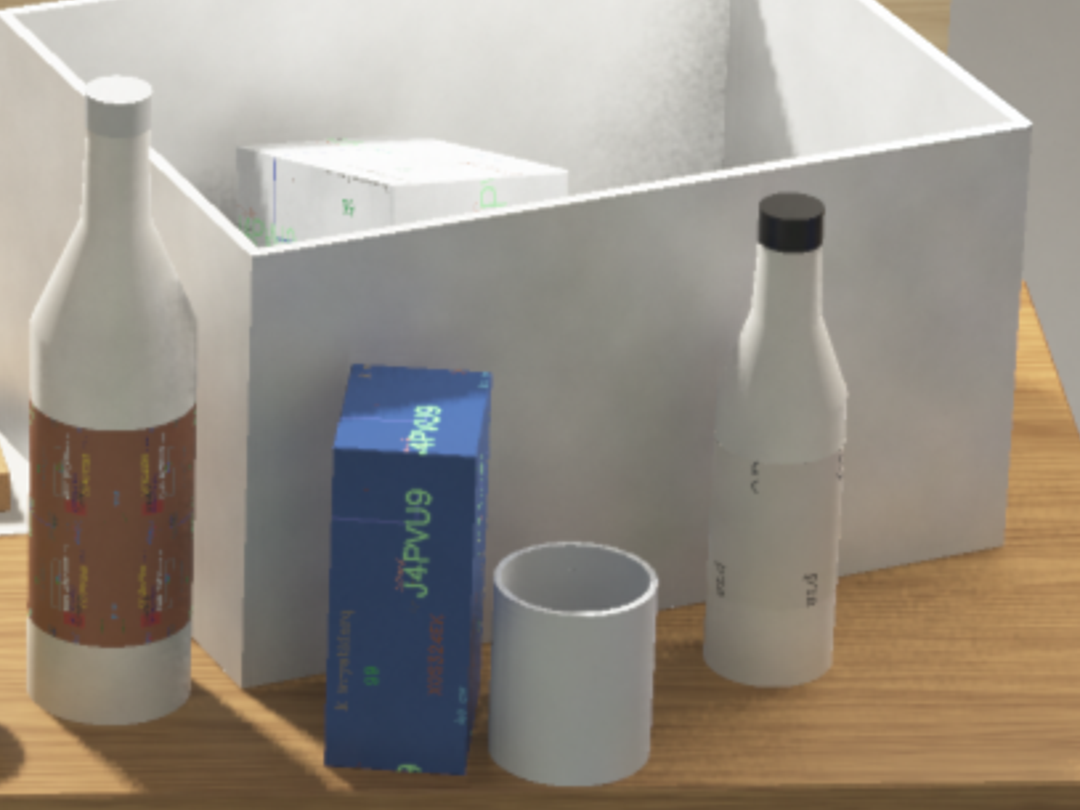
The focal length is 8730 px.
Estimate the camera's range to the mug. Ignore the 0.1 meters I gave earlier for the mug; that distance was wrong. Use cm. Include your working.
Real size: about 7.2 cm
Edge pixels: (493, 660), (652, 667)
Apparent size = sqrt((652 - 493)^2 + (667 - 660)^2) = 159 px
Distance = focal length * real size / apparent size = 8730 * 7.2 / 159 = 395.3 cm
